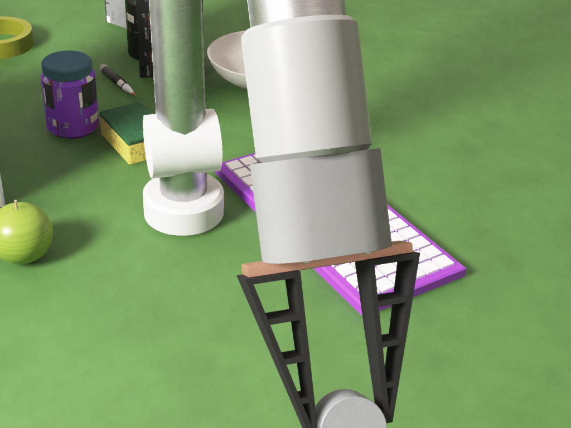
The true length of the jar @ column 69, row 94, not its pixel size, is 10.7 cm.
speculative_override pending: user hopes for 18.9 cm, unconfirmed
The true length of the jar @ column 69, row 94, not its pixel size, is 10.7 cm.
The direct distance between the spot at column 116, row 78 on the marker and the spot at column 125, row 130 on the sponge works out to 18.4 cm.
